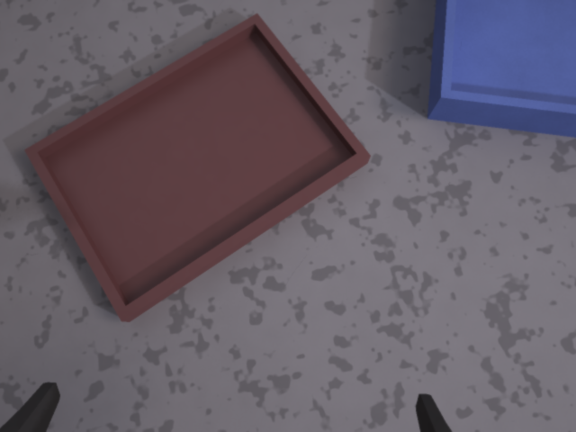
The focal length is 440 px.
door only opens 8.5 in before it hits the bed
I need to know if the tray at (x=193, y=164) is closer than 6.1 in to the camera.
no
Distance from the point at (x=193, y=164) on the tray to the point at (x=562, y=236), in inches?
7.3 in
